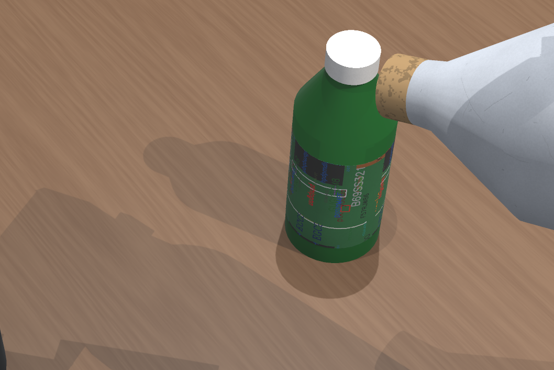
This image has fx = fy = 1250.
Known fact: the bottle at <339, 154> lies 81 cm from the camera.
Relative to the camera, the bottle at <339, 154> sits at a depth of 81 cm.
